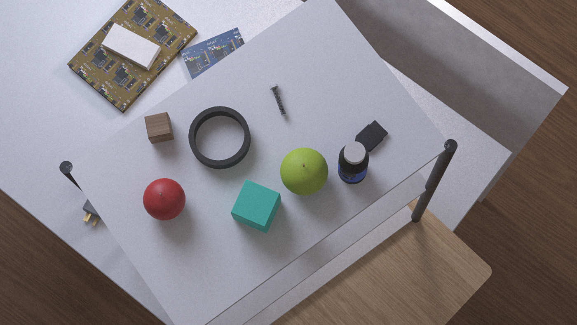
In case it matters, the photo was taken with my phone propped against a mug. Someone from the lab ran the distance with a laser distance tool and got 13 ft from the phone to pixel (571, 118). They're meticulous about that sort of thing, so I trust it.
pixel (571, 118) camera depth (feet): 13
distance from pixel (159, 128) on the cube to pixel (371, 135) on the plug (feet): 1.4
